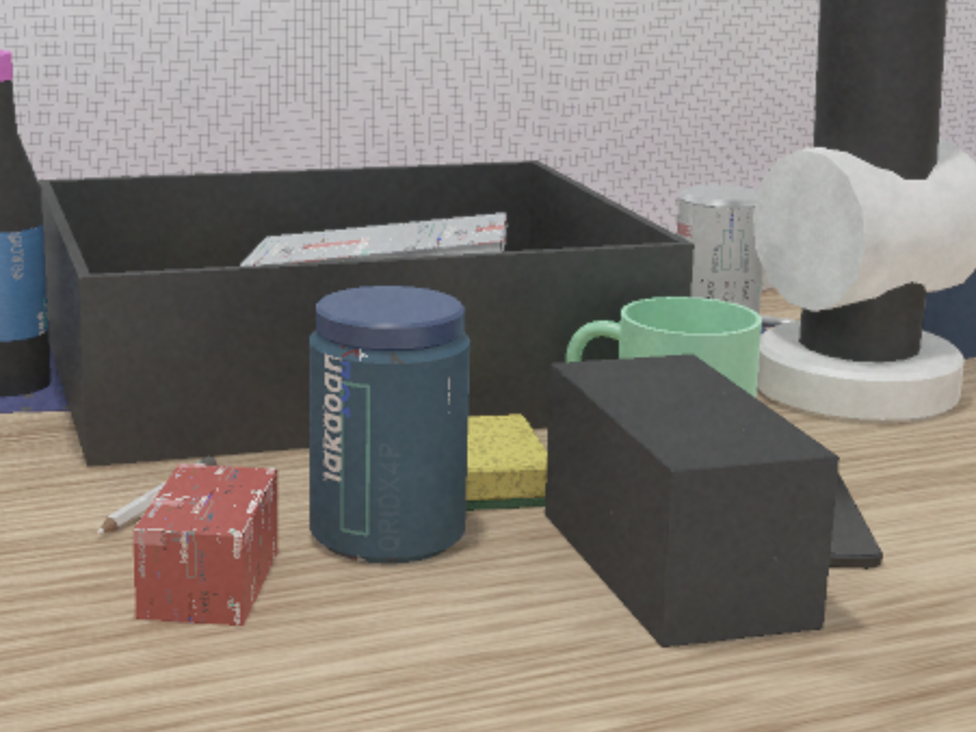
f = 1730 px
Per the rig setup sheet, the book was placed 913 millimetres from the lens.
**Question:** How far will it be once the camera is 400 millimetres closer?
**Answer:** 513 millimetres

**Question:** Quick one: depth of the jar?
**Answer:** 681 millimetres

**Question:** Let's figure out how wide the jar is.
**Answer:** 63 millimetres

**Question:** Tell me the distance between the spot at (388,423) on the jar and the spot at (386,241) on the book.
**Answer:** 248 millimetres

